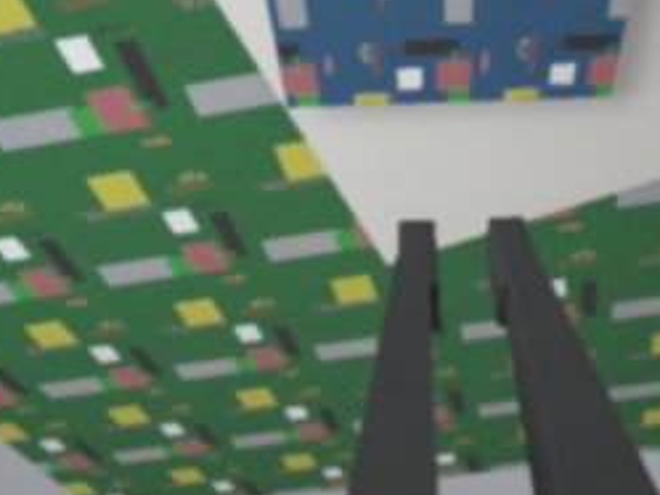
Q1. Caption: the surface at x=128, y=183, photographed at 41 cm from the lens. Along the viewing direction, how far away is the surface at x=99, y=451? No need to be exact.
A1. 71 cm

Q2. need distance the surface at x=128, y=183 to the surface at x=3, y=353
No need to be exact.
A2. 27 cm

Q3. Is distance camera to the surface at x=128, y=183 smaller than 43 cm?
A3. yes

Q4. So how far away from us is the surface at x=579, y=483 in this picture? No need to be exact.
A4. 7 cm

